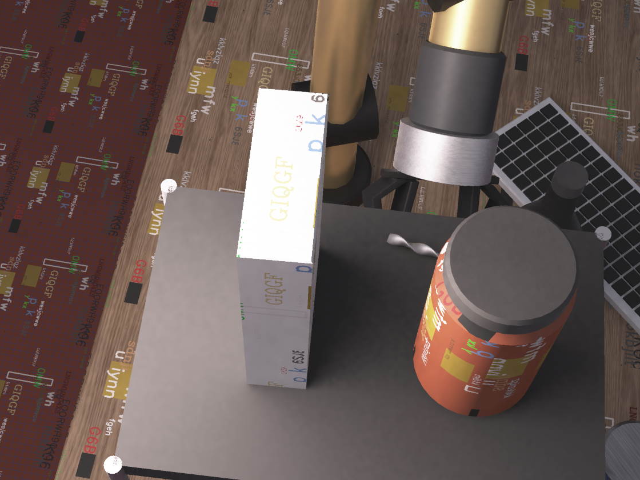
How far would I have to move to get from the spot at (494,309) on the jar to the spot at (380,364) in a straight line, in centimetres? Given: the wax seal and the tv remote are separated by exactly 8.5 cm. 14.4 cm.
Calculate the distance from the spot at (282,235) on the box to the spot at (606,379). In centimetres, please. 81.6 cm.
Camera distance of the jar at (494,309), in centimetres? 54.5 cm.
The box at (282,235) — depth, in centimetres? 52.2 cm.
